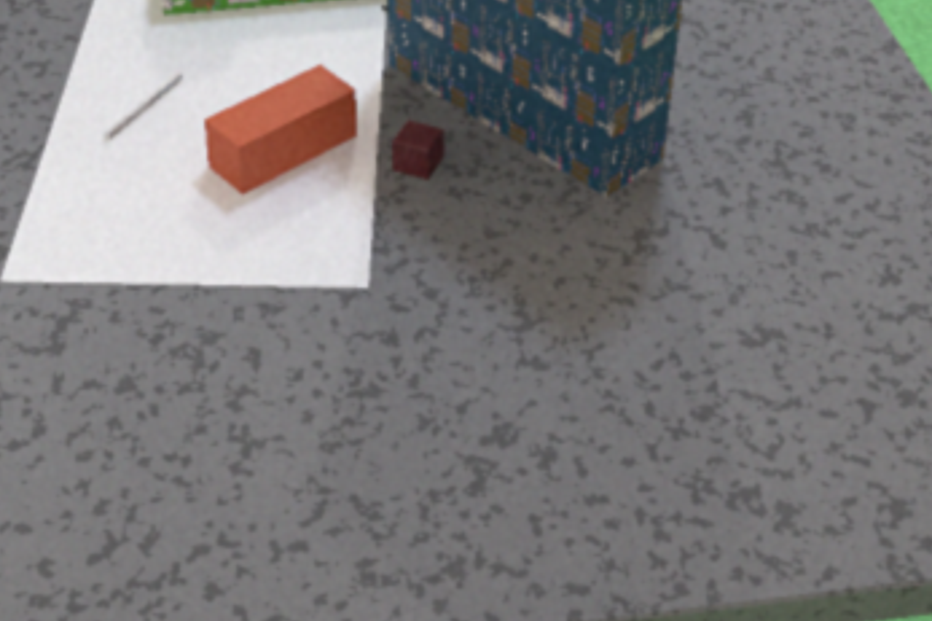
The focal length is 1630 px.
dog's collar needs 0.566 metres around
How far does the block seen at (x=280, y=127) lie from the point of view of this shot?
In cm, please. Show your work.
Physical span: about 11.0 cm
Edge pixels: (207, 164), (356, 90)
Apparent span = sqrt((356 - 207)^2 + (164 - 90)^2) = 166 px
Depth = focal length * physical span / apparent span = 1630 * 11.0 / 166 = 108.0 cm
